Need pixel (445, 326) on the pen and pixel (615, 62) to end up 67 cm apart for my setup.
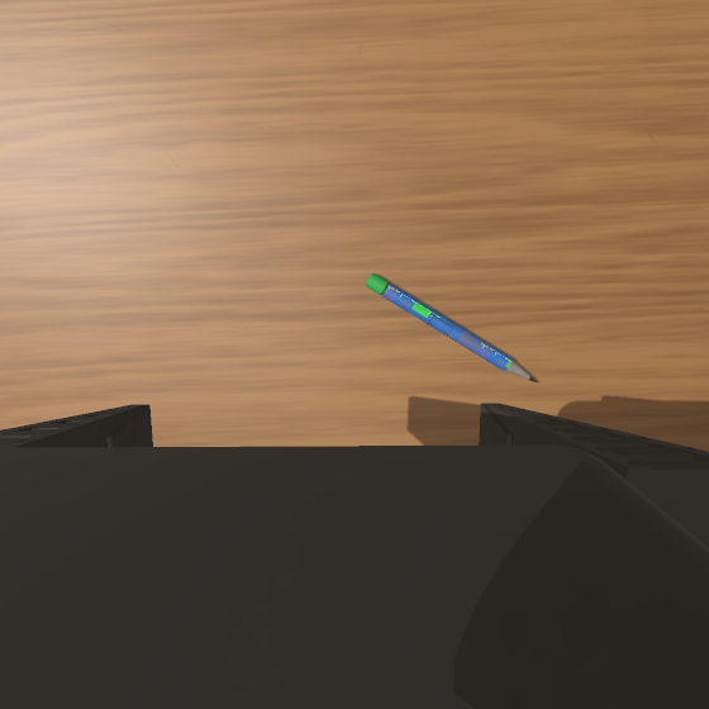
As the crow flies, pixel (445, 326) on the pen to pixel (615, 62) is 14.2 cm.
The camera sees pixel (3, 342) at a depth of 26.9 cm.
